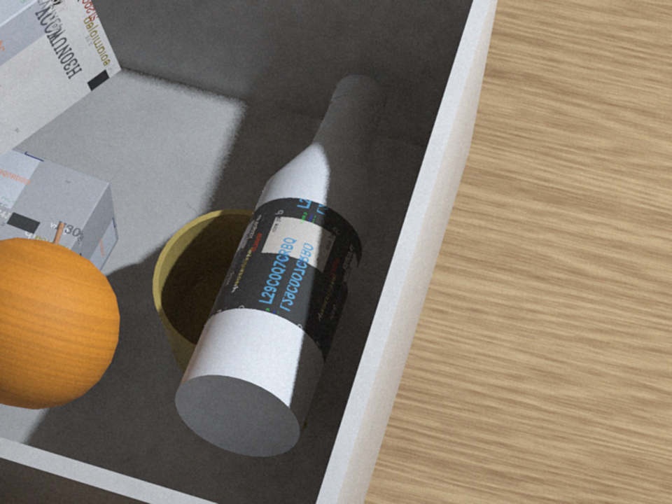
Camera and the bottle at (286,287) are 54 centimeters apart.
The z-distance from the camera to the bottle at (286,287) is 54 centimeters.
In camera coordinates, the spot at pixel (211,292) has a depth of 67.9 centimeters.
